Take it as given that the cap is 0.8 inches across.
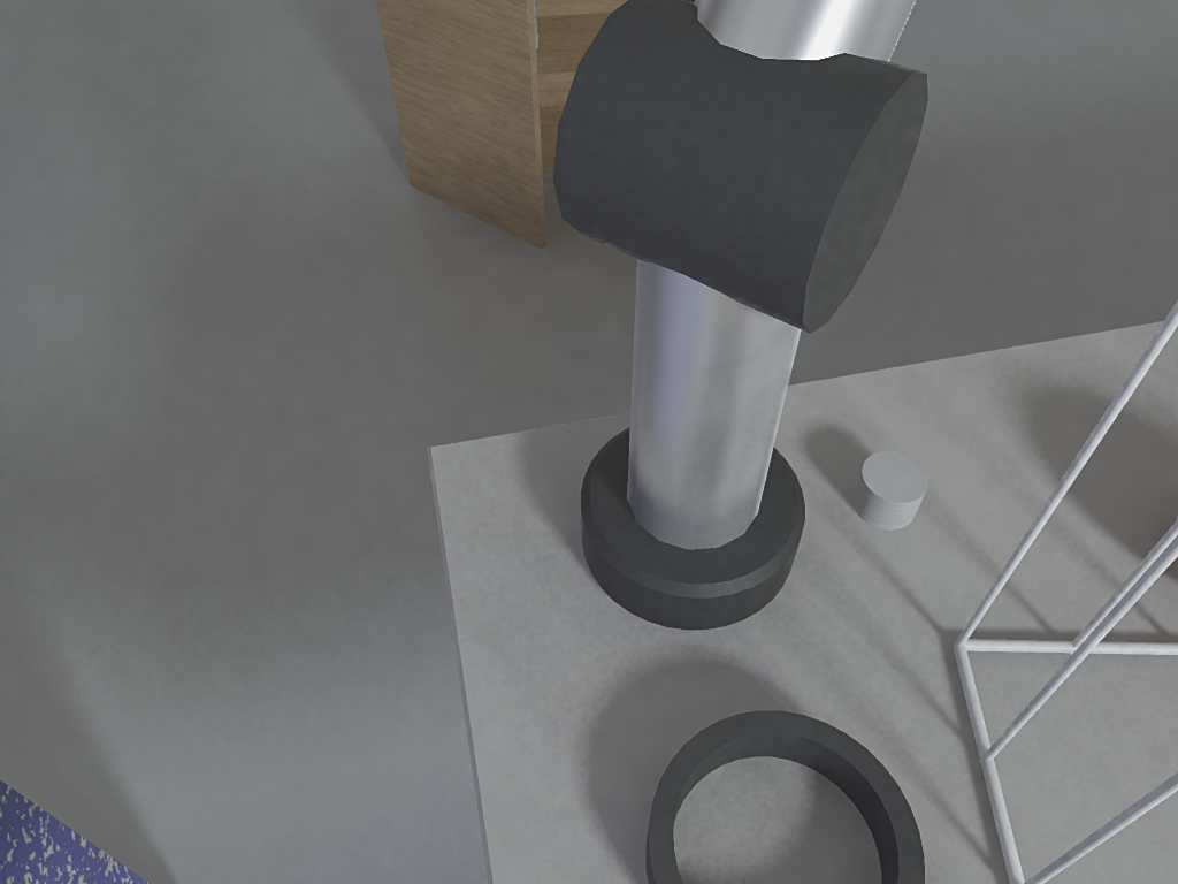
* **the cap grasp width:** 0.8 inches
